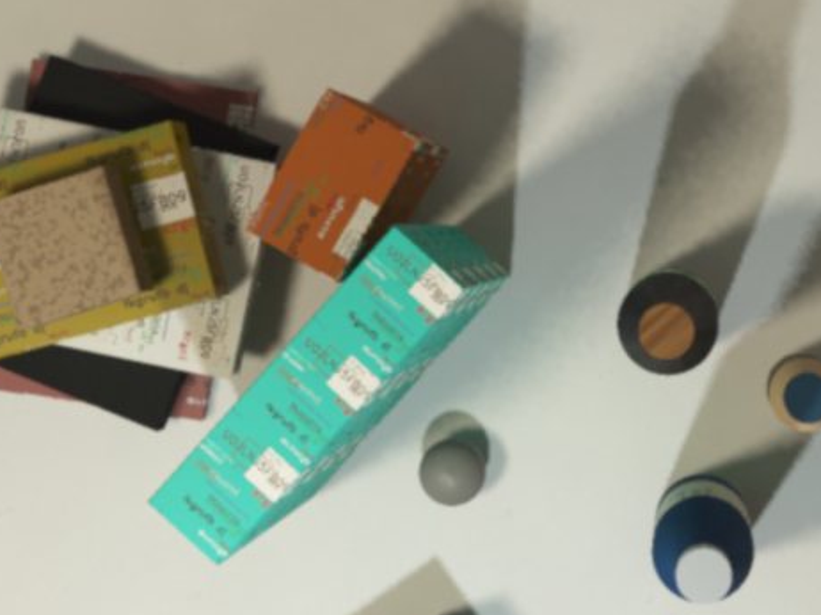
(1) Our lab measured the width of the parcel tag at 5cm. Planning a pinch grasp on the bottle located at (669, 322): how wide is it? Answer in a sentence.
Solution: Width-wise, the bottle located at (669, 322) comes in at 6cm.
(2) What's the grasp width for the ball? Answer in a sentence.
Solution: Measured across, the ball comes to 4cm.
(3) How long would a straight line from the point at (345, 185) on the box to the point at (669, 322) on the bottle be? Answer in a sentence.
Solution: Measured point to point, the point at (345, 185) on the box and the point at (669, 322) on the bottle are 21cm apart.
